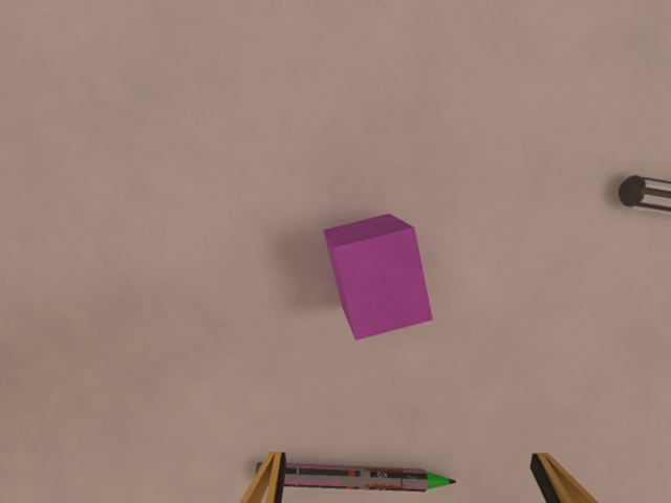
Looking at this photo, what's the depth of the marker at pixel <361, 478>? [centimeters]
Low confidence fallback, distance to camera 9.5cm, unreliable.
about 29.4 cm

